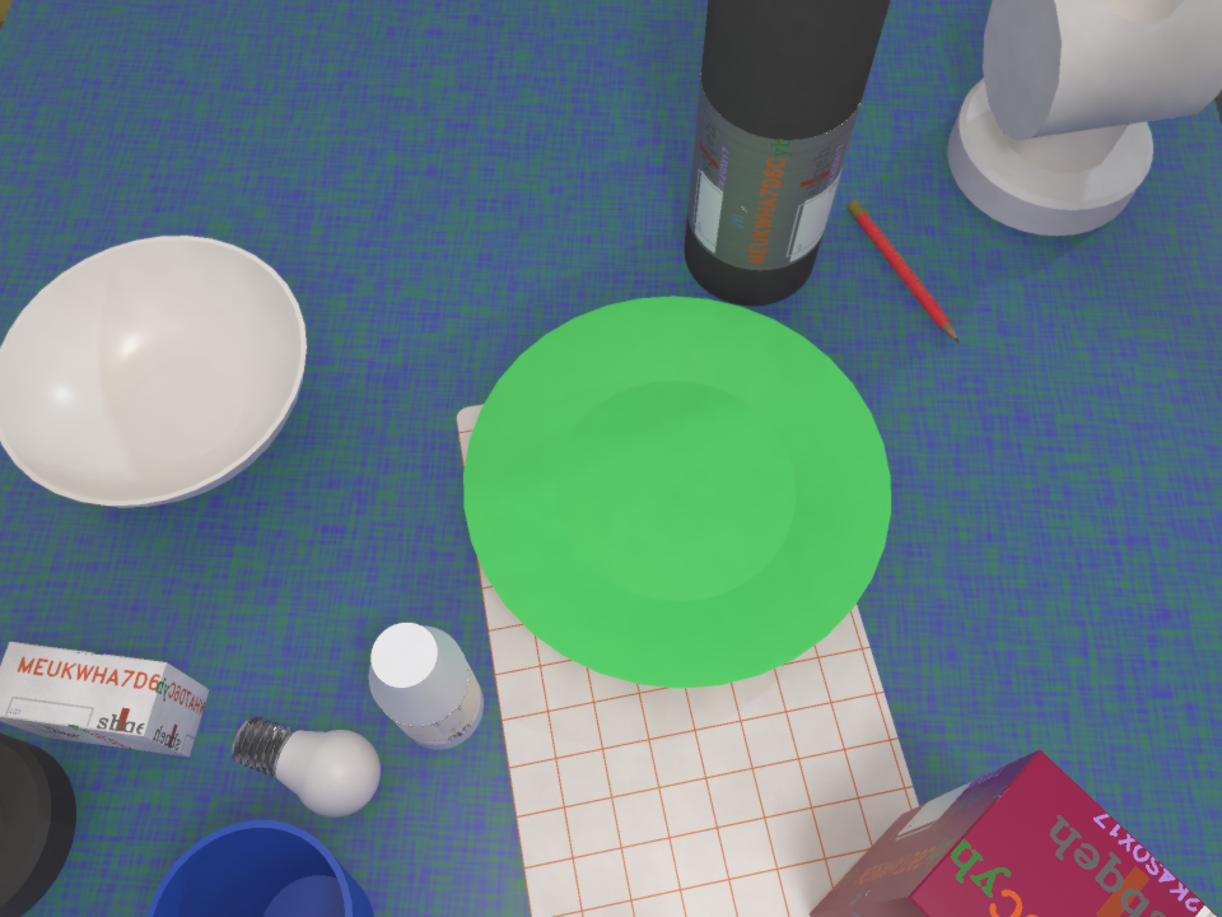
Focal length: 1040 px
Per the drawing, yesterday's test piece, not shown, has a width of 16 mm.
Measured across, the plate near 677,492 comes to 247 mm.
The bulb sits 519 mm from the camera.
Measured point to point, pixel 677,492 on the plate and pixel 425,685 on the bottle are 208 mm apart.
